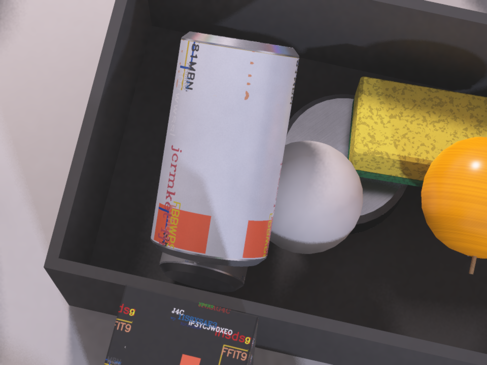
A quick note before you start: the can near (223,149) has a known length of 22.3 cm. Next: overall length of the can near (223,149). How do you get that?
Real size = 22.3 cm (your figure)
No estimate is needed, so the answer is 22.3 cm.
